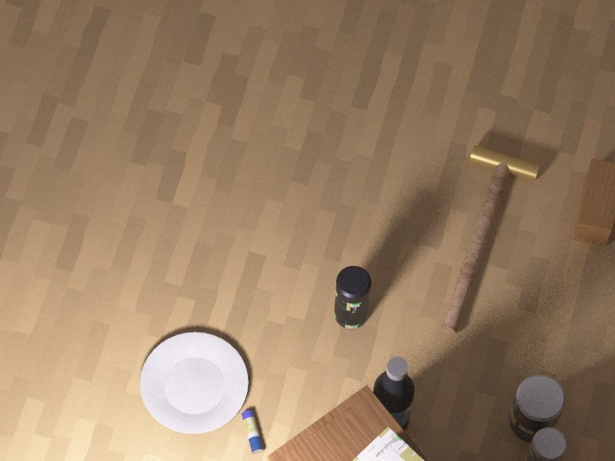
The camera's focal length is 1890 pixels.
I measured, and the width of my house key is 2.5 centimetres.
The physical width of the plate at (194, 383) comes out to 16 centimetres.
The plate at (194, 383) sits 292 centimetres from the camera.
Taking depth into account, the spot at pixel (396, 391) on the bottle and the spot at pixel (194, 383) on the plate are 35 centimetres apart.
